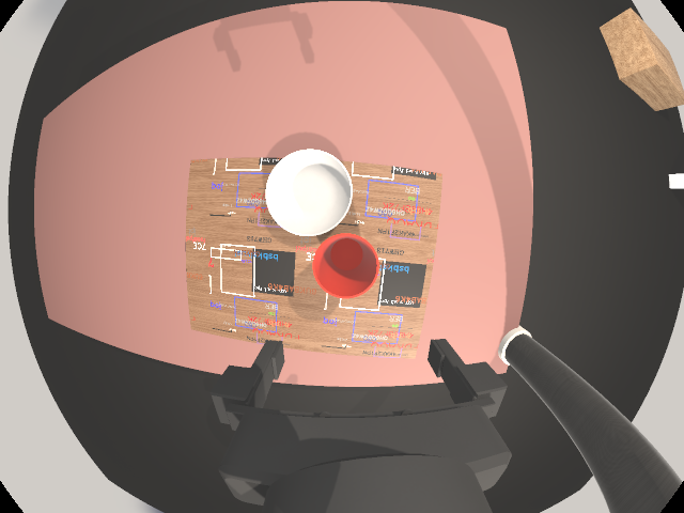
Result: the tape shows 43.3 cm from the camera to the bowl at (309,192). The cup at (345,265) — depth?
45.2 cm
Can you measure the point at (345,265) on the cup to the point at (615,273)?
203.1 cm
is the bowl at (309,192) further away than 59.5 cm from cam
no
